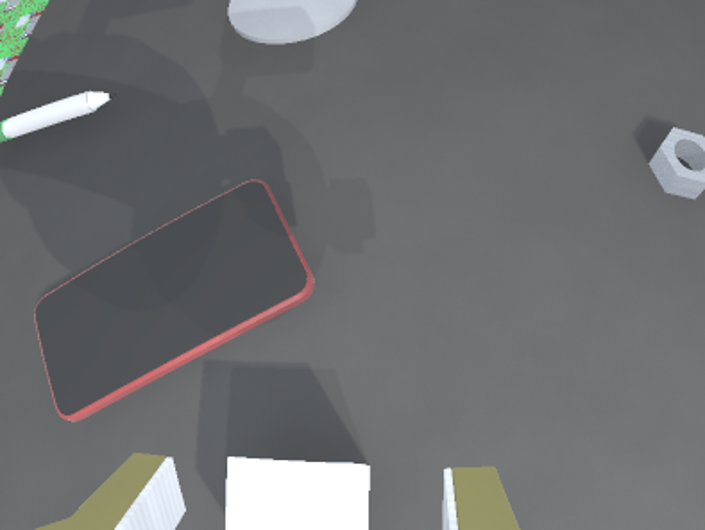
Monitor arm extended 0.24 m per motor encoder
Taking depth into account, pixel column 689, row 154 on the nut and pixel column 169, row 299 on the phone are 0.28 m apart.
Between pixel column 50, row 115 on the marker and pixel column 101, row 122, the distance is 0.04 m.
